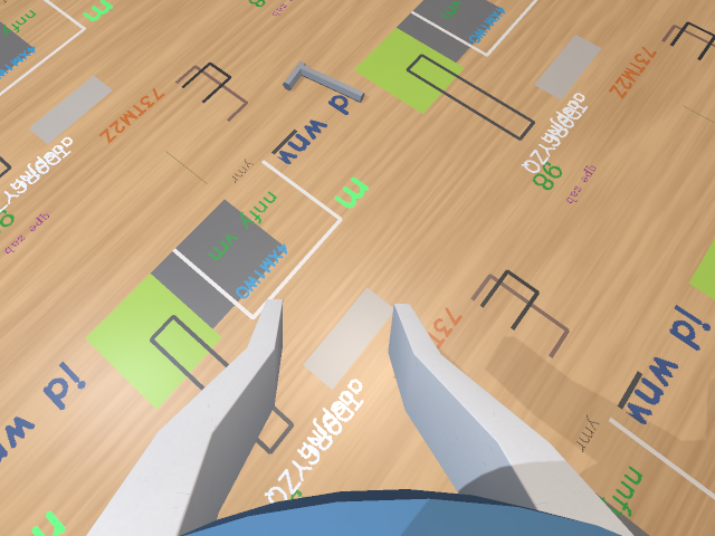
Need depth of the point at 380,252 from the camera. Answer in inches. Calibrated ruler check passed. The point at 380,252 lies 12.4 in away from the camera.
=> 12.4
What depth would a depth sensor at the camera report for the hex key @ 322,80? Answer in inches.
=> 13.9
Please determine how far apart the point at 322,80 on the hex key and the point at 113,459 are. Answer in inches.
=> 13.2
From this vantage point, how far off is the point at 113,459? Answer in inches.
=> 10
